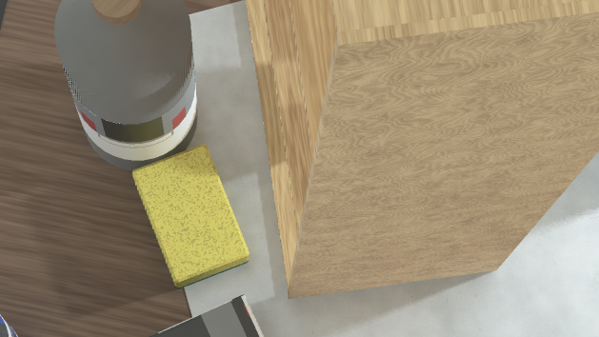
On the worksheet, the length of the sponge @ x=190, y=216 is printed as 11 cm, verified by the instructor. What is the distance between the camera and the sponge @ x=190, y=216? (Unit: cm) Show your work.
Real size: about 11.0 cm (from the question)
Endpoints: (168, 157), (214, 274)
Size in the image = sqrt((214 - 168)^2 + (274 - 157)^2) = 126 px
Focal length: about 1910 px
Distance from the camera = focal length * real size / size in the image = 1910 * 11.0 / 126 = 166.7 cm
